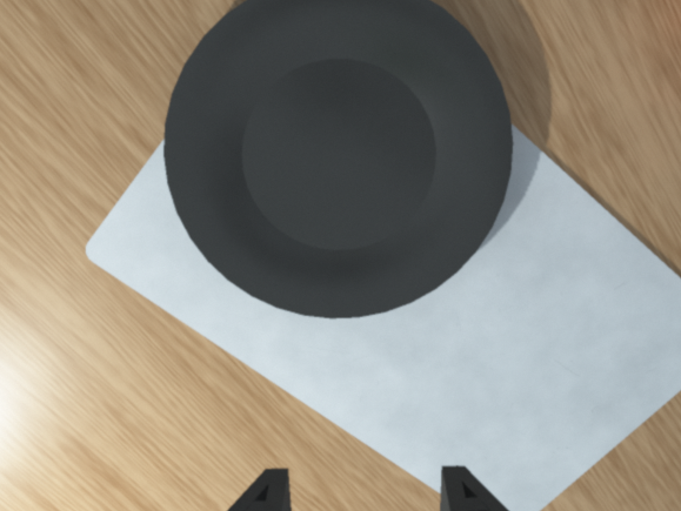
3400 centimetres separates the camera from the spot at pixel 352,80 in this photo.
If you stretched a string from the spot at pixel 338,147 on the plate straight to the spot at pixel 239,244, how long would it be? ~8.8 centimetres
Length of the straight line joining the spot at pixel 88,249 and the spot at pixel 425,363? Roughly 24.3 centimetres in a straight line.
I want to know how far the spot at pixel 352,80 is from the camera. About 39.1 centimetres, going by the photo. Is 3400 centimetres a typo?
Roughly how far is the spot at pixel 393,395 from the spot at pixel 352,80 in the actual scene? approx 22.7 centimetres
